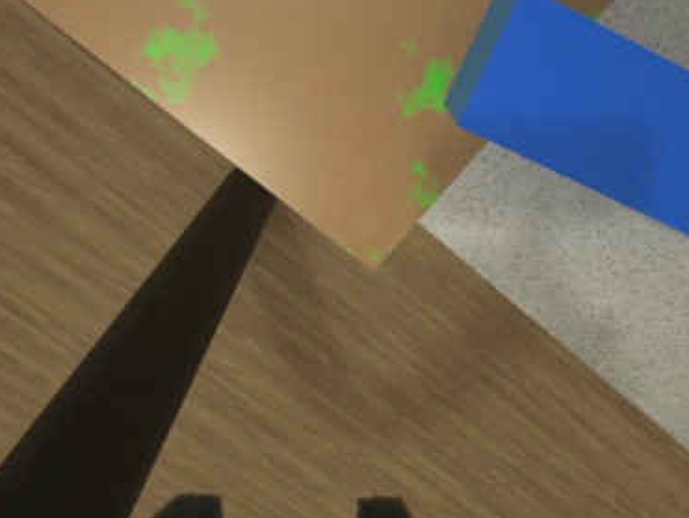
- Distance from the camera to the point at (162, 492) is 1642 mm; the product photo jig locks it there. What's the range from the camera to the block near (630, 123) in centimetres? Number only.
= 25.7
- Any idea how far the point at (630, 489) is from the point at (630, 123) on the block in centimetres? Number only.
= 155.9
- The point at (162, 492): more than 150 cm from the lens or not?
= Yep.
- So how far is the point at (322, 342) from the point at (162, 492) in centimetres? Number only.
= 55.2
